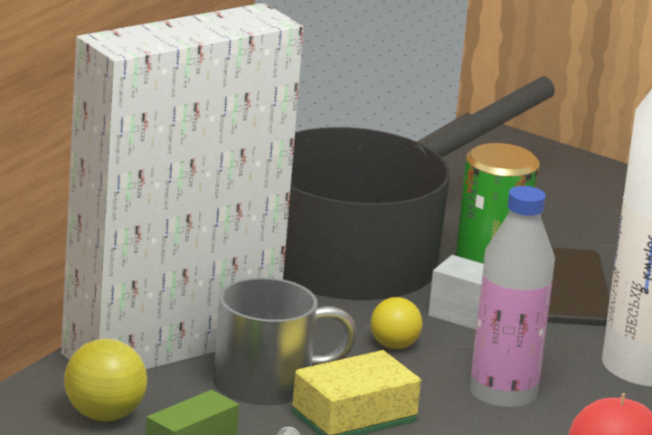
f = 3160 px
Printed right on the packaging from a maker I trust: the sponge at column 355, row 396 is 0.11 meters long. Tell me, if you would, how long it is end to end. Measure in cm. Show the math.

Actual span ≈ 11.0 cm (from the question)
So the length is 11.0 cm.
